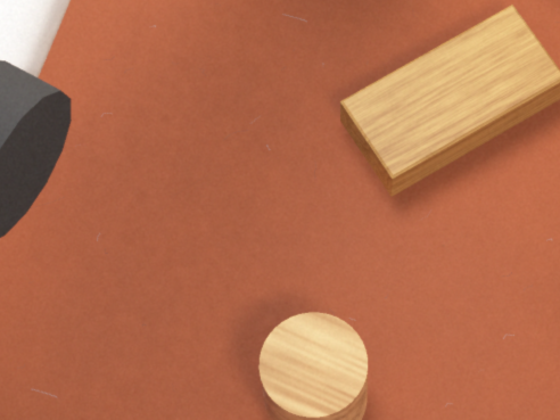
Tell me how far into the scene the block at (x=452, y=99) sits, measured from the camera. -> ~1145 mm.
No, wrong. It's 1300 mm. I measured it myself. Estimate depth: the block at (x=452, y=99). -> 1300 mm.
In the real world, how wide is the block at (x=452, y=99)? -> ~70 mm.
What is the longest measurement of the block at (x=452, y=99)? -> ~140 mm.
